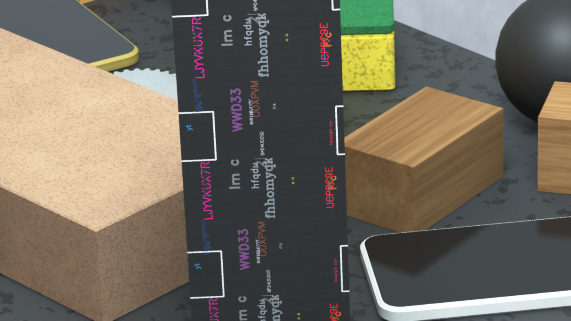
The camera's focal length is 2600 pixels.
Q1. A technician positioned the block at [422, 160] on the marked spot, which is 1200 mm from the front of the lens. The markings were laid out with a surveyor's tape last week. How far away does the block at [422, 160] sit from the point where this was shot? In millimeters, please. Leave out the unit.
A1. 1200

